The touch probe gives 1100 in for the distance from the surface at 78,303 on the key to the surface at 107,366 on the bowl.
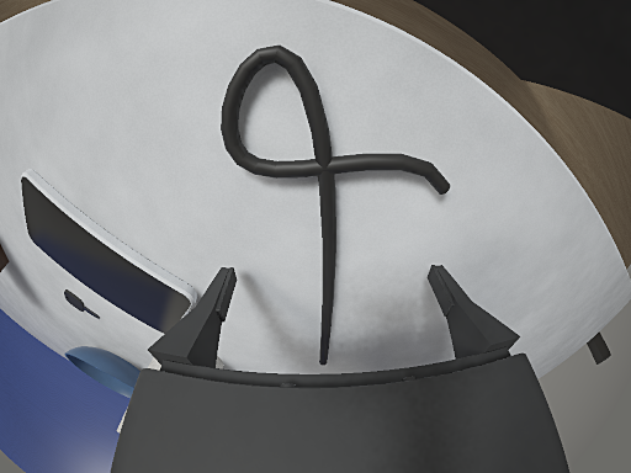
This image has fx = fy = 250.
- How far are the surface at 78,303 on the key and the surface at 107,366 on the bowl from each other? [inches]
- That 1100 in doesn't fit this picture. I'd estimate 3.8 in.
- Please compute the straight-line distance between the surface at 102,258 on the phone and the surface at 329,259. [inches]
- 5.1 in
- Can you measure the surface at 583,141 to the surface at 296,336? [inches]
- 64.9 in
